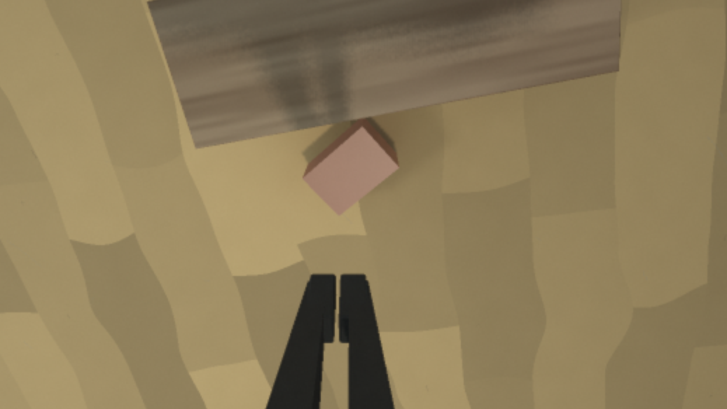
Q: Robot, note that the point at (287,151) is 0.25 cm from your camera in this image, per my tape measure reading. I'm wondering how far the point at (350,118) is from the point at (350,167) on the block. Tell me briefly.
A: Approximately 0.068m.
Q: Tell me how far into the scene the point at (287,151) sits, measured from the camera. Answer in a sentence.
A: It looks closer to 0.247m, so I'd double-check that 0.25 cm.
